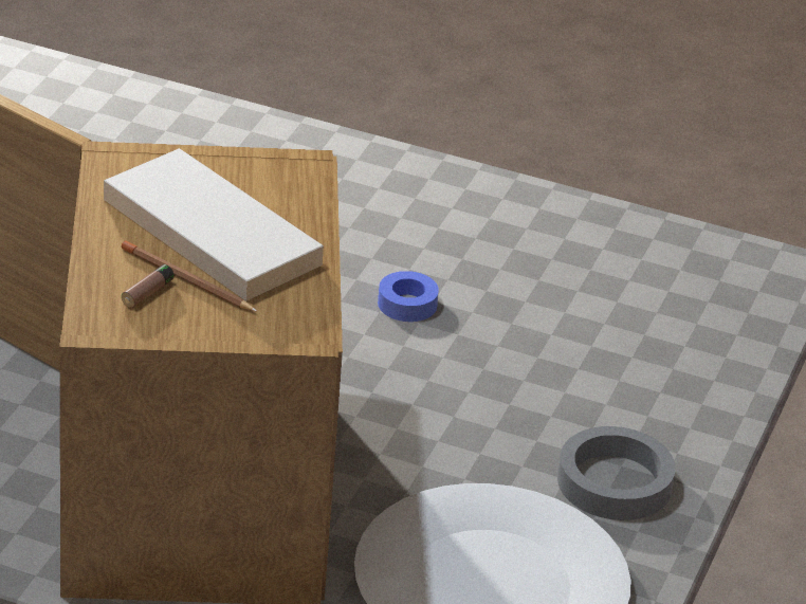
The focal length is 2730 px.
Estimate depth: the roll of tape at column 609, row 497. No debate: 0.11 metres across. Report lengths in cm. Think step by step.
Actual span ≈ 11.0 cm, as given
Endpoints: (559, 463), (673, 482)
Apparent span = √((673 − 559)² + (482 − 463)²) = 116 px
Depth = focal length × actual span / apparent span = 2730 × 11.0 / 116 = 258.9 cm
